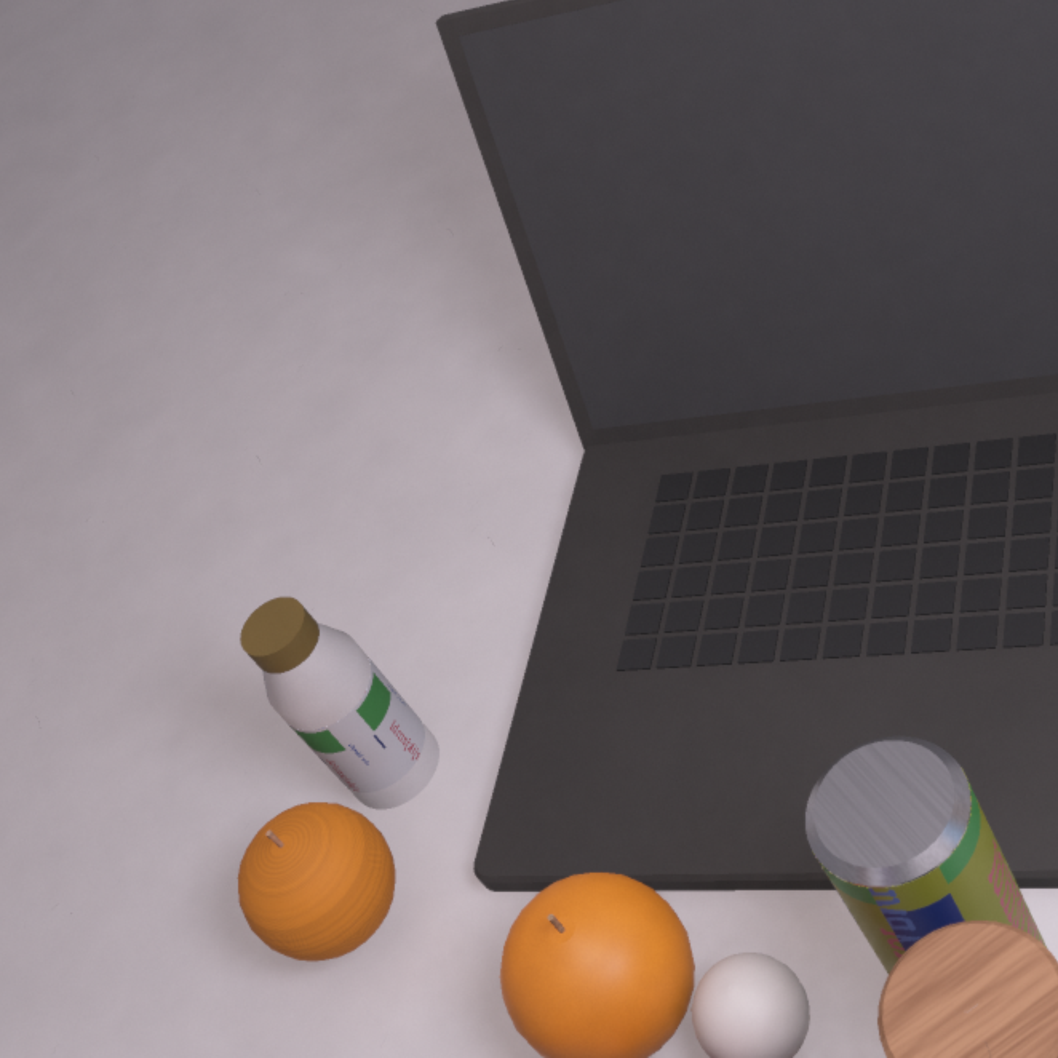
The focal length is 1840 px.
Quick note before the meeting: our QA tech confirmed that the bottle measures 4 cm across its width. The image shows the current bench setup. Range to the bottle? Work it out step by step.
Actual size = 4.0 cm (as stated)
Endpoints: (299, 735), (376, 666)
Apparent size = sqrt((376 - 299)**2 + (735 - 666)**2) = 103 px
Depth = focal length * actual size / apparent size = 1840 * 4.0 / 103 = 71.5 cm
